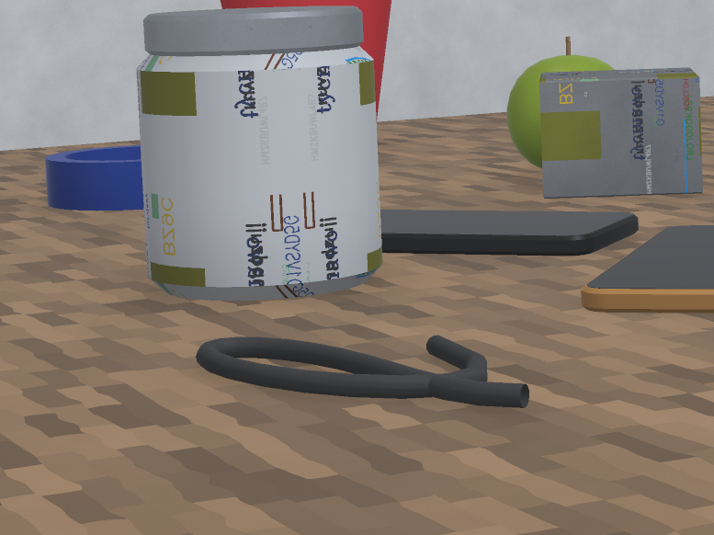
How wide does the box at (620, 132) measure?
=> 7.8 cm
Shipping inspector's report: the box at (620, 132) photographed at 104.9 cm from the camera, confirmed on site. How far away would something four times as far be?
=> 419.6 cm
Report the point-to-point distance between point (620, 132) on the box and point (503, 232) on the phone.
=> 18.7 cm
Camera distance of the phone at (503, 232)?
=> 87.5 cm
